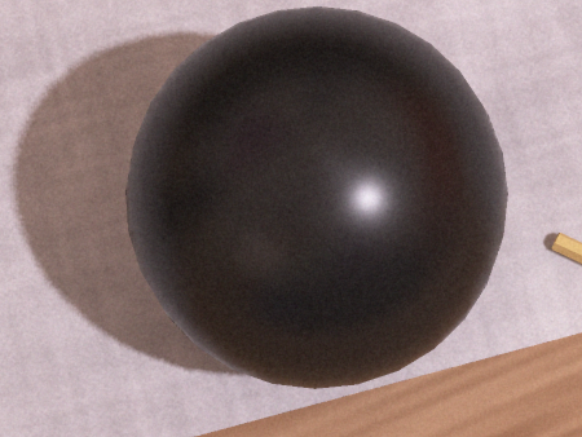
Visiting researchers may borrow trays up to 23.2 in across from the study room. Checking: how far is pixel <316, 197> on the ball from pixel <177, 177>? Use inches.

0.9

